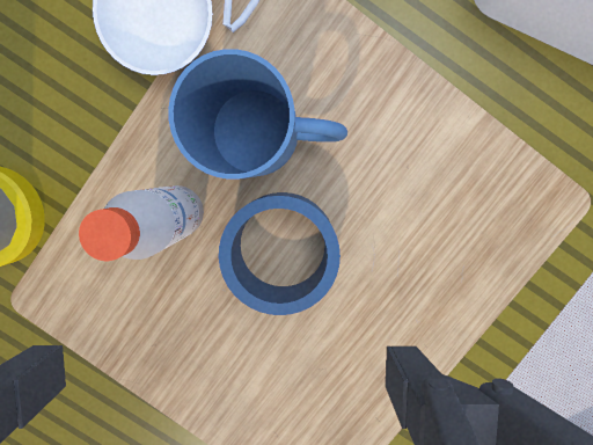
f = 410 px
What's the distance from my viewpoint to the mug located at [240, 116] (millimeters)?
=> About 349 millimetres
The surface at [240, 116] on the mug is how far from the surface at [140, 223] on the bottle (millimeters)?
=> About 143 millimetres
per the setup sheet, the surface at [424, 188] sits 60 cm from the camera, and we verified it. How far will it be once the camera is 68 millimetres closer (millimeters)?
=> 532 millimetres
